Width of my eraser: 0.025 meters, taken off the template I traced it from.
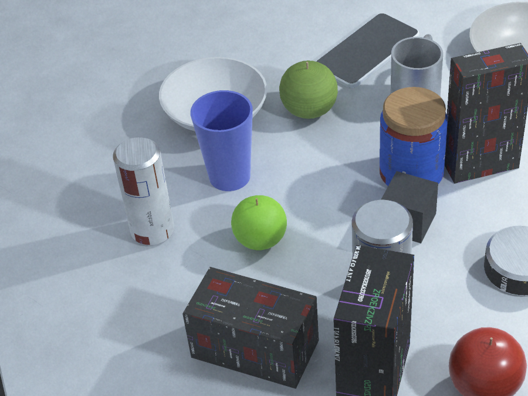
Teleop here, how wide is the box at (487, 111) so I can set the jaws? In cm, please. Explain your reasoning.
Distance ≈ 136.9 cm
Edge pixels: (447, 110), (526, 116)
Size in the image = √((526 - 447)² + (116 - 110)²) = 79 px
Focal length ≈ 1130 px
True size = distance · size in the image / focal length = 136.9 · 79 / 1130 = 9.6 cm
